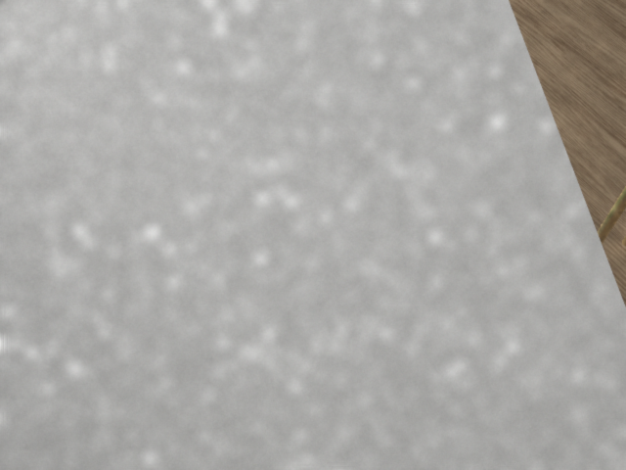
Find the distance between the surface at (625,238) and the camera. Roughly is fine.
Approx. 70 cm.
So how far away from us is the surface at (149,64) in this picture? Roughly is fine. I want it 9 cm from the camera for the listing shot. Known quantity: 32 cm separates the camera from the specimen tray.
Approx. 16 cm.
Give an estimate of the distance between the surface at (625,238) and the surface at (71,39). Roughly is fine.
Approx. 66 cm.
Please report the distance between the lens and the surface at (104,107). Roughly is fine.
Approx. 15 cm.
